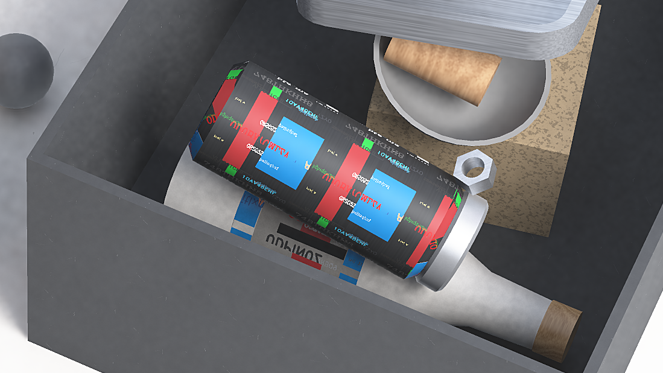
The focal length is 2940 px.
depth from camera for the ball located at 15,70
approx. 1.65 metres

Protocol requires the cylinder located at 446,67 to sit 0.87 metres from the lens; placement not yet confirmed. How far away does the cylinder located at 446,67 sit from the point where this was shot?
approx. 1.56 metres

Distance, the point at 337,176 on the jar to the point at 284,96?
approx. 0.05 metres

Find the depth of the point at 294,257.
approx. 1.59 metres

